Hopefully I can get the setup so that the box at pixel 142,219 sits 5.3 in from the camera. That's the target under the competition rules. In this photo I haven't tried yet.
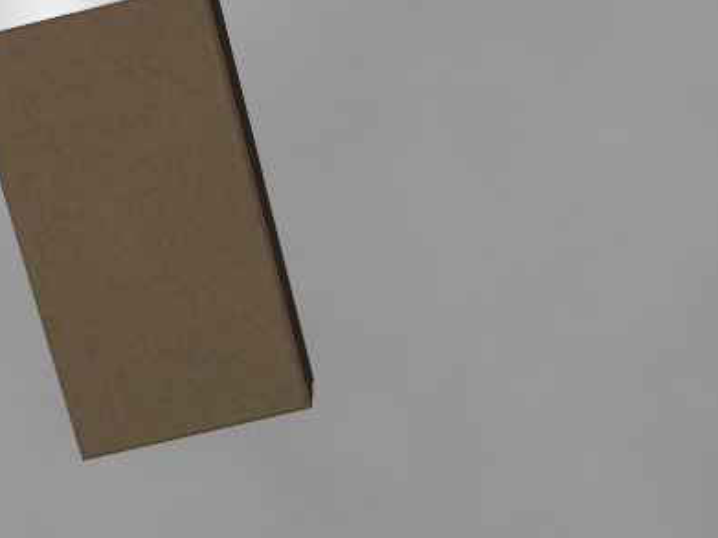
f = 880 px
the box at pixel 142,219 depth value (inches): 6.1
